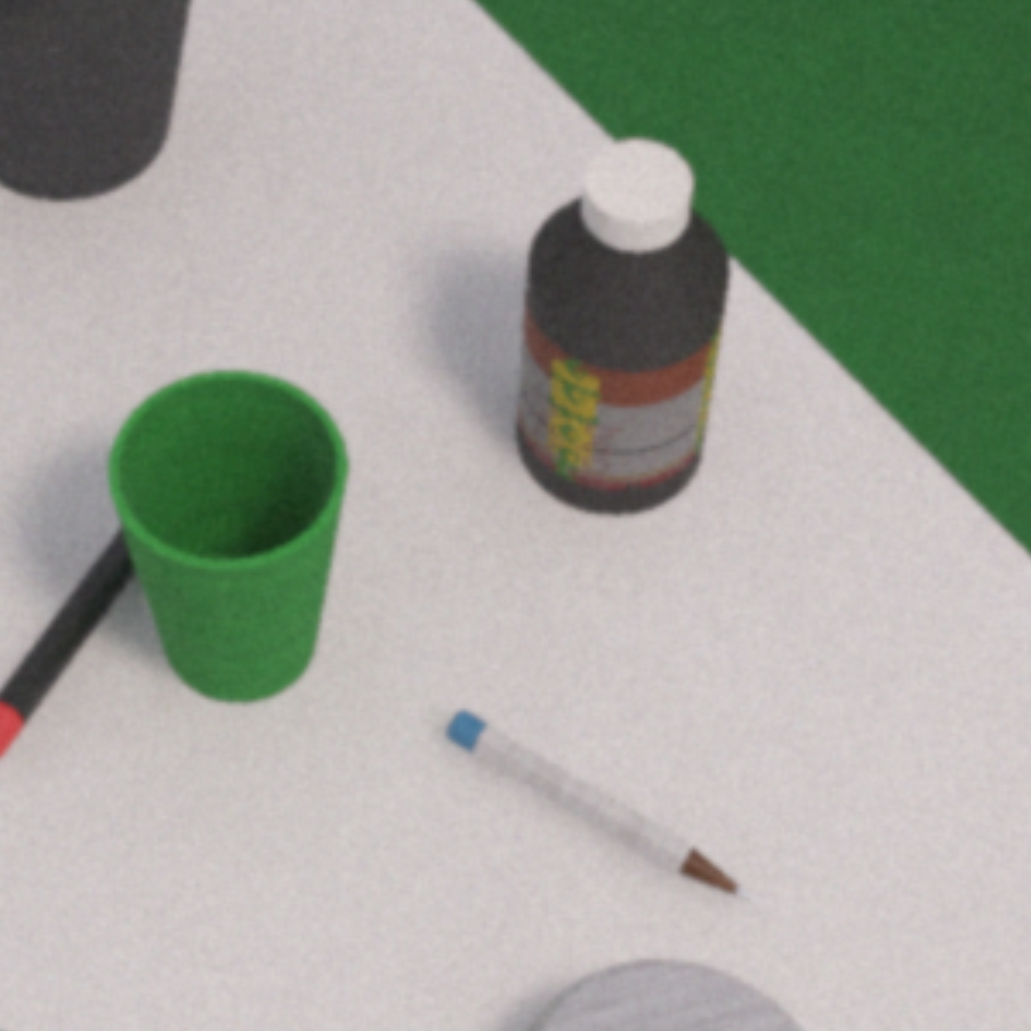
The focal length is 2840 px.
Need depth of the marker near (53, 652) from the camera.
about 85 cm

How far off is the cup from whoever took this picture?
about 84.9 cm

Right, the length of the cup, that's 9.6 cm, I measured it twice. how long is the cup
9.6 cm

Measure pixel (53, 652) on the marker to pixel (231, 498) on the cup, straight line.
about 7.1 cm

